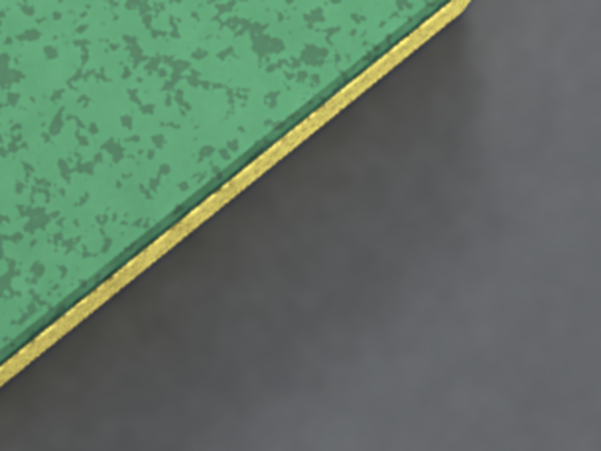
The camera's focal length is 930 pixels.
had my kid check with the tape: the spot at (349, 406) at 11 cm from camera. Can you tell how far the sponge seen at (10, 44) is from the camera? 9 cm
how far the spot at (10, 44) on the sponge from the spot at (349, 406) 6 cm
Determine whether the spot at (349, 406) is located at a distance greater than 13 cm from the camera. No
